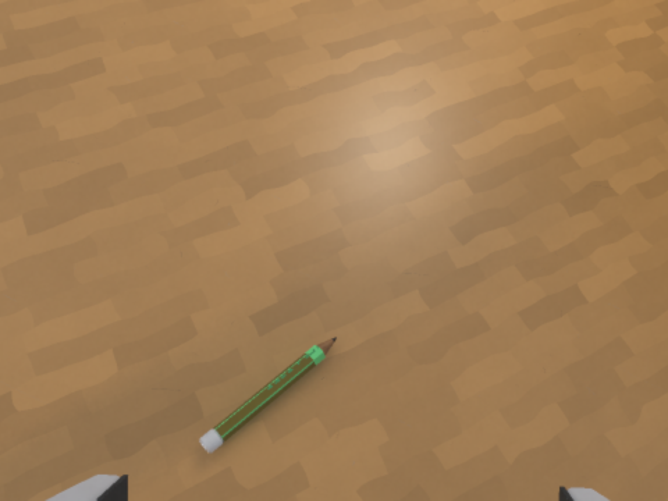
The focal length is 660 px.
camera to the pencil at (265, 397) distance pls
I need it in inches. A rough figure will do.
Somewhere near 15 inches.
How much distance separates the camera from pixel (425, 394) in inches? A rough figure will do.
The camera is 16 inches from pixel (425, 394).
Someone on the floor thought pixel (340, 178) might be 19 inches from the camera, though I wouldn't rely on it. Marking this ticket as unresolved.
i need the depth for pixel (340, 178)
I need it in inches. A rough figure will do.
Roughly 18 inches from the viewpoint.
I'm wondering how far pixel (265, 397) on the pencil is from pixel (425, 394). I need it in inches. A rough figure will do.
4 inches
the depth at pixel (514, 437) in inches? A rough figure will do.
I'd estimate 15 inches.
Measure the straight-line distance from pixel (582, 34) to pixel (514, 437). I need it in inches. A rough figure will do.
Estimated: 14 inches.
